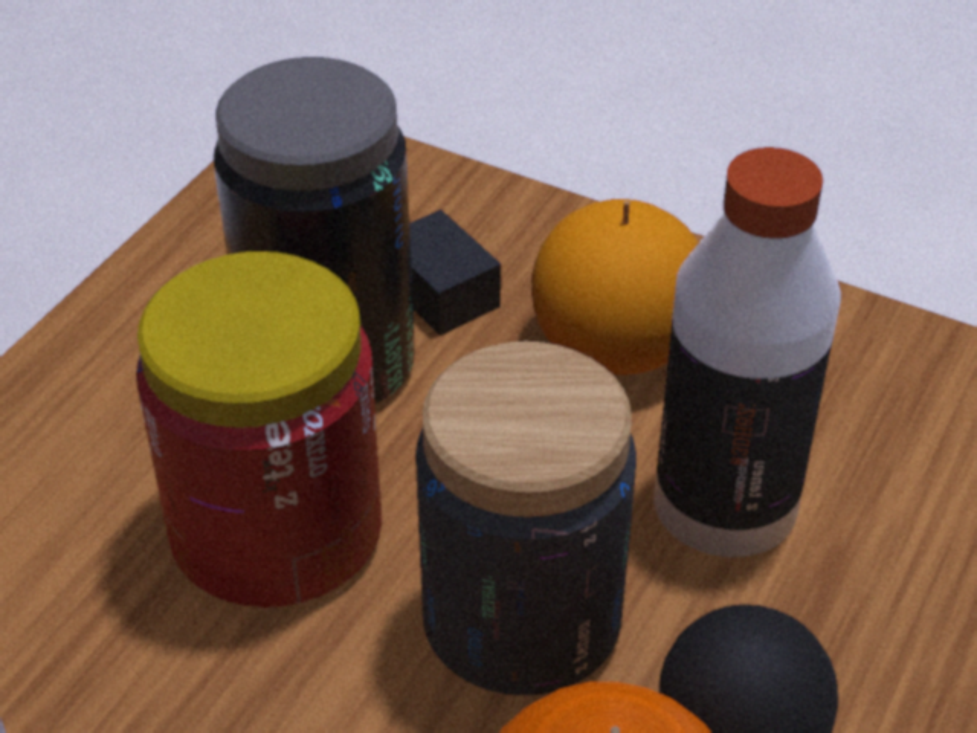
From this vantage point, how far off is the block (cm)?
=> roughly 68.3 cm
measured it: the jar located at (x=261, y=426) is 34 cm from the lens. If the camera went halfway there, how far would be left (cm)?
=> 17 cm
